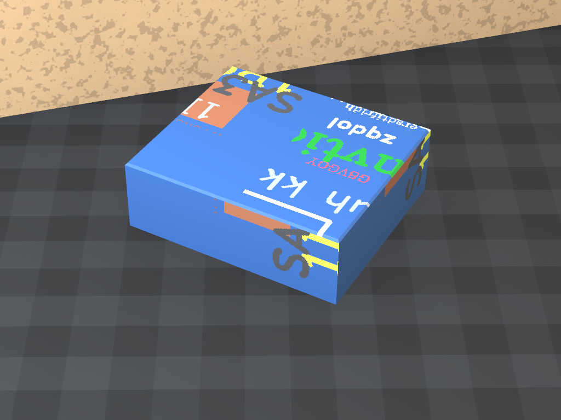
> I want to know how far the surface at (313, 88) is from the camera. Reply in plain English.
The surface at (313, 88) sits about 53.1cm away.
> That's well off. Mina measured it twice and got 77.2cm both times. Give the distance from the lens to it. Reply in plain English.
It's 77.2cm, as stated.
